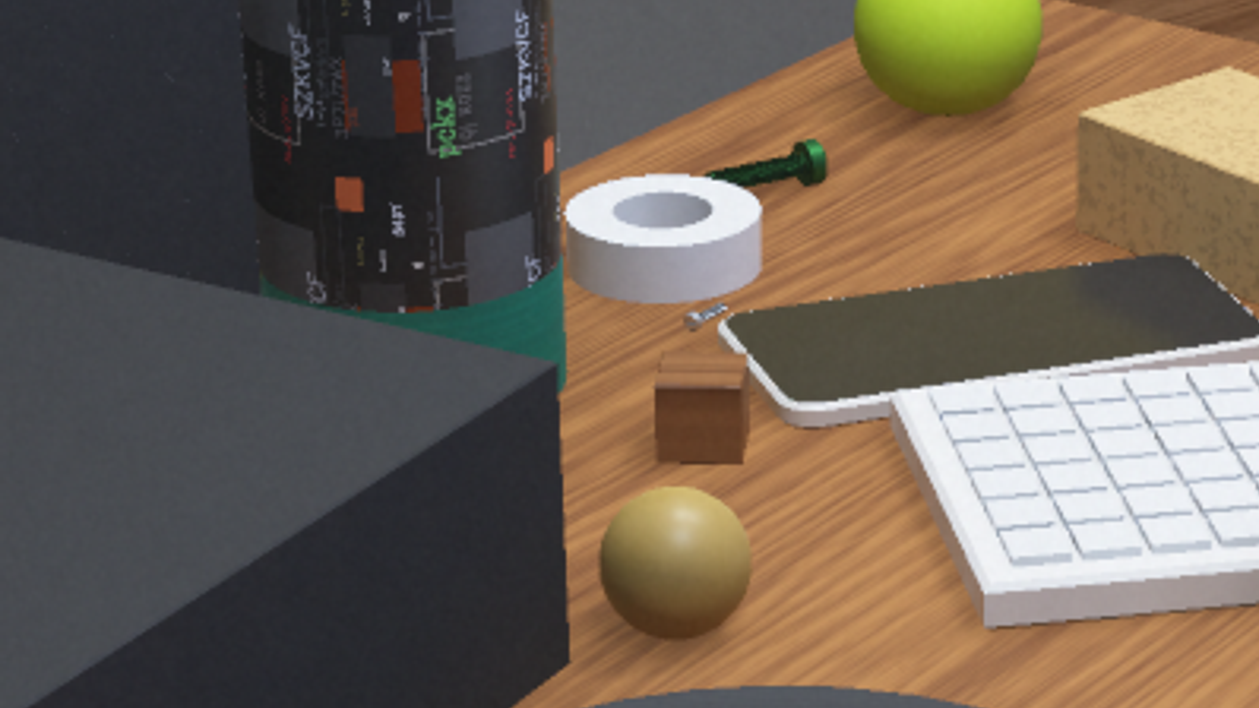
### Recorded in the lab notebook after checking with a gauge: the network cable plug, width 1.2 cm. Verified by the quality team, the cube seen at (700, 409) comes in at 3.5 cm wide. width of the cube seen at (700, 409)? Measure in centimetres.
3.5 cm

